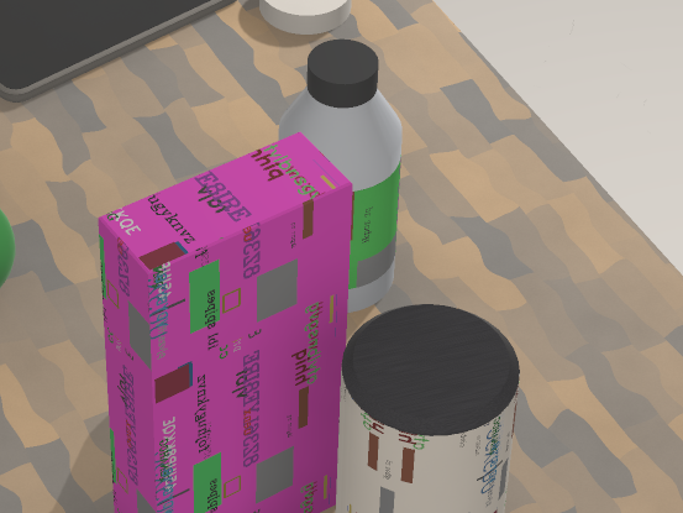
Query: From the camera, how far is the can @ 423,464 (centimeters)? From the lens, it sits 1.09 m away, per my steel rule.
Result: 109 cm
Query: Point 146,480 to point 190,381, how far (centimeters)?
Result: about 6.8 cm
